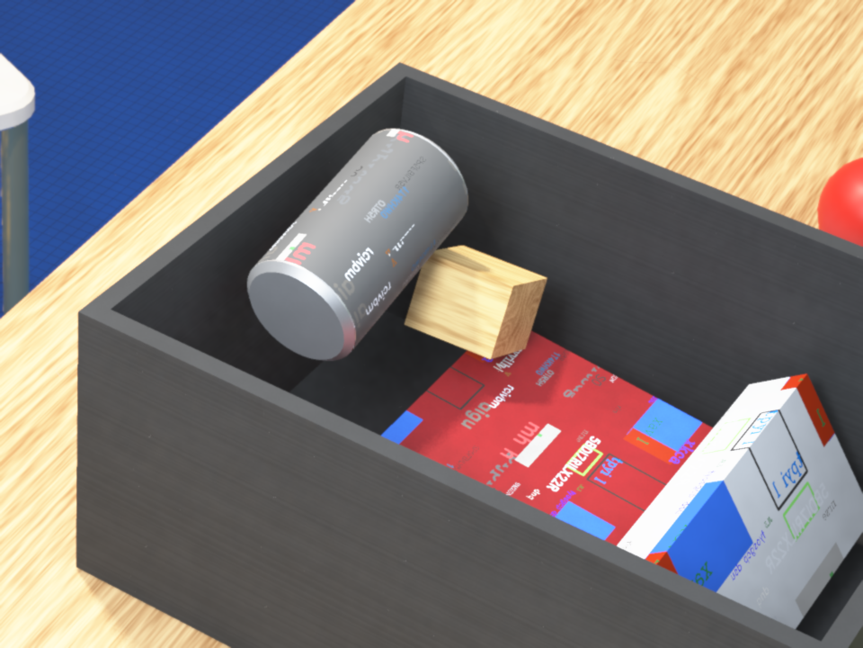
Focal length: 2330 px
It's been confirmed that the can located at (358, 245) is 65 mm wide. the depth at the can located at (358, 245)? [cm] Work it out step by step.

Real size ≈ 6.5 cm (given)
Edge pixels: (312, 202), (405, 285)
Size in the image = √((405 - 312)² + (285 - 202)²) = 125 px
Depth = focal length × real size / size in the image = 2330 × 6.5 / 125 = 121.2 cm
